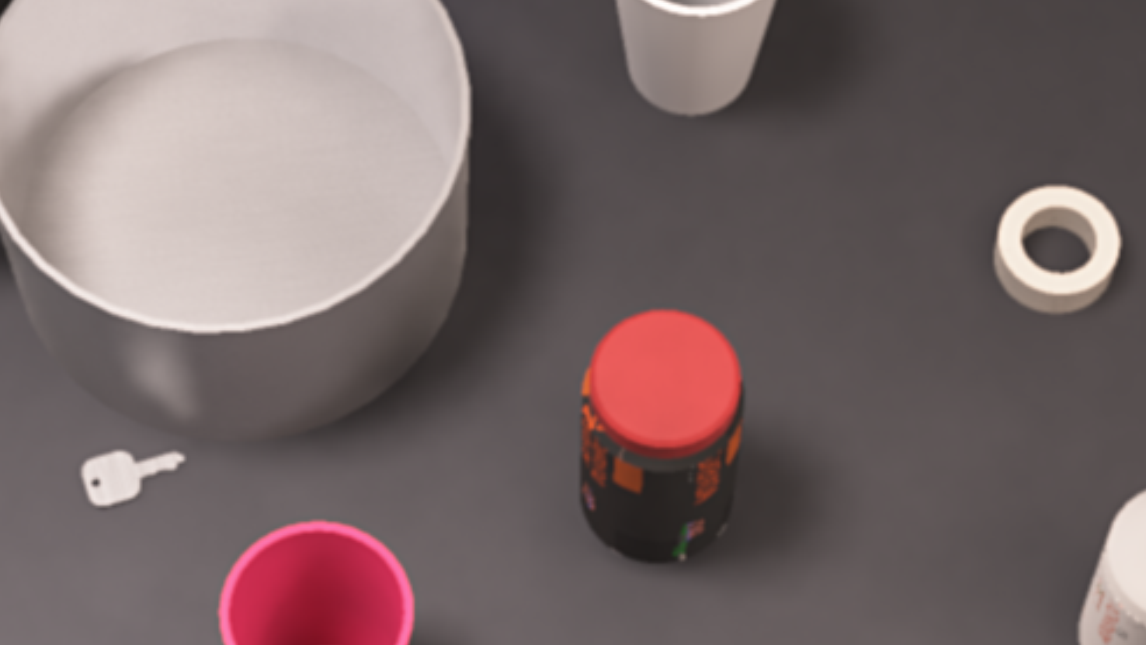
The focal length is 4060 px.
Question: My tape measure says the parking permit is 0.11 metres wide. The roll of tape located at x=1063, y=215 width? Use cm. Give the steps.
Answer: Depth ≈ 169.6 cm
Endpoints: (995, 249), (1116, 249)
Size in pixels = 1116 − 995 = 121 px
Real size = depth × size in pixels / focal length = 169.6 × 121 / 4060 = 5.1 cm
